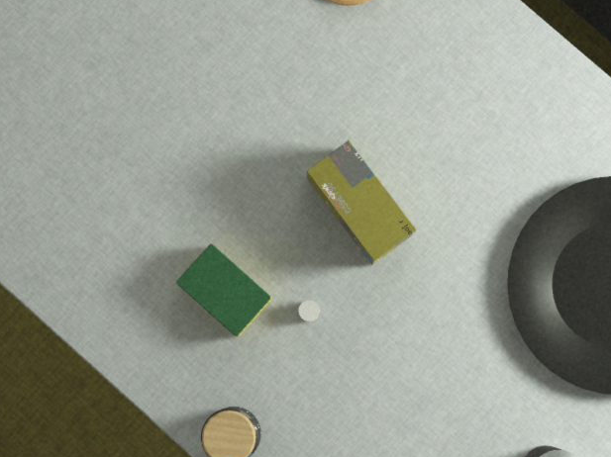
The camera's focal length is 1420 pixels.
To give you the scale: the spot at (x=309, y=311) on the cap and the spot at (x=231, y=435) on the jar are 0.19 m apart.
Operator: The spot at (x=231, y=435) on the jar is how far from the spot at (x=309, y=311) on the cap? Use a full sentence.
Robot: Measured point to point, the spot at (x=309, y=311) on the cap and the spot at (x=231, y=435) on the jar are 0.19 m apart.
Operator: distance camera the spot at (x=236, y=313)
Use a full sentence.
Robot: Seen from the camera, the spot at (x=236, y=313) lies at a depth of 1.71 m.
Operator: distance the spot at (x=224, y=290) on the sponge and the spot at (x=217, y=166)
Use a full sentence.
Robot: Taking depth into account, the spot at (x=224, y=290) on the sponge and the spot at (x=217, y=166) are 0.16 m apart.
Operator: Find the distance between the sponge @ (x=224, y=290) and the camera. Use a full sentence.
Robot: The sponge @ (x=224, y=290) has a depth from the camera of 1.71 m.
